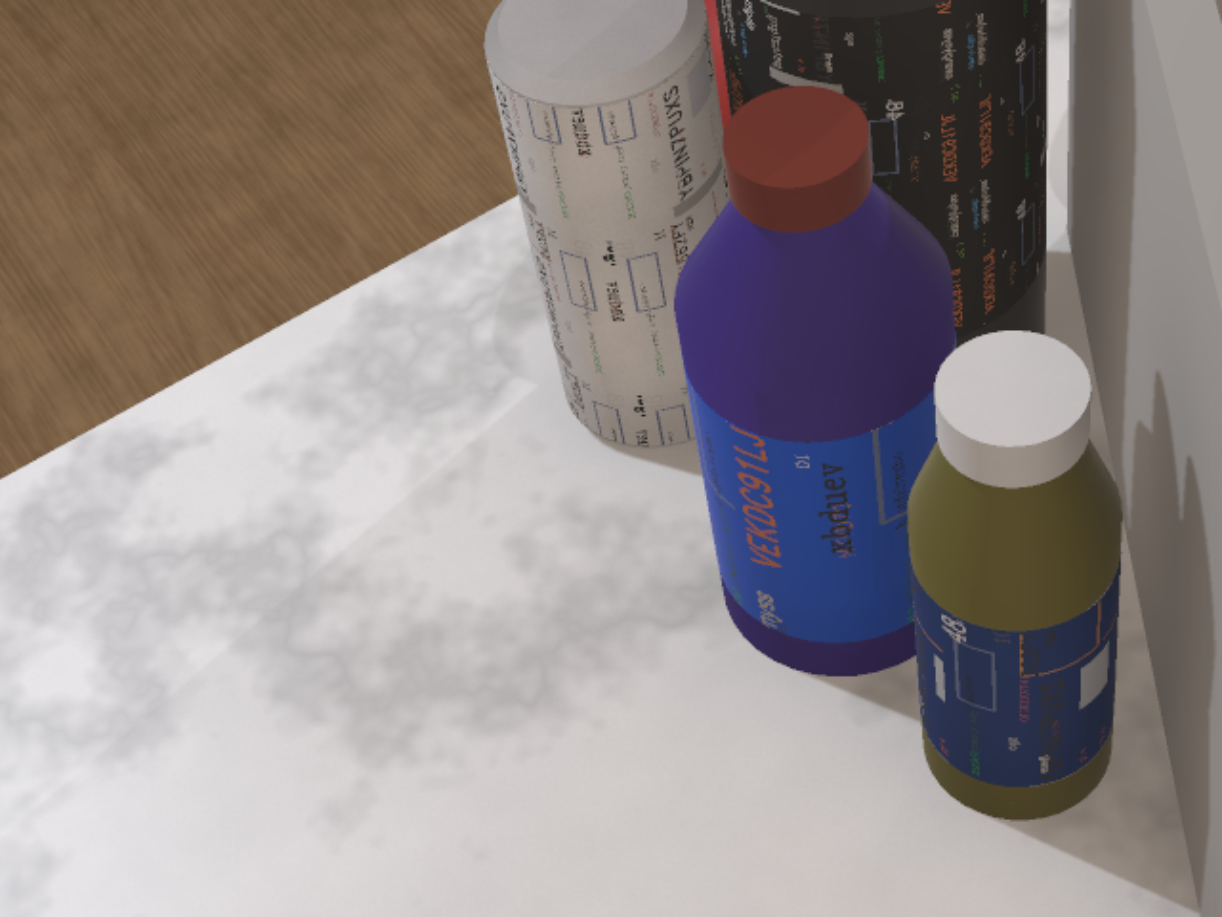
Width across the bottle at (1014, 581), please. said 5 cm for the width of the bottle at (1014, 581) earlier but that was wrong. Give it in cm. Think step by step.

Depth ≈ 49.8 cm
Edge pixels: (911, 575), (1119, 575)
Apparent size = 1119 − 911 = 208 px
Focal length ≈ 2370 px
True size = depth × apparent size / focal length = 49.8 × 208 / 2370 = 4.4 cm
